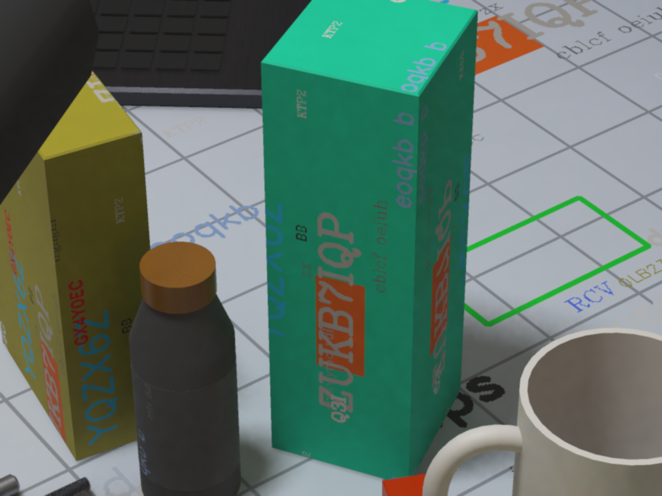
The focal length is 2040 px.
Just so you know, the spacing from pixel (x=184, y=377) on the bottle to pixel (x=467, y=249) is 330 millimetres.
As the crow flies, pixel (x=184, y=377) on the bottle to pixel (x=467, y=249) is 330 millimetres.
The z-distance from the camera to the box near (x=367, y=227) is 1113 millimetres.
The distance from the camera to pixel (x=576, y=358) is 1124 millimetres.
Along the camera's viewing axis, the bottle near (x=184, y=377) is 1132 millimetres out.
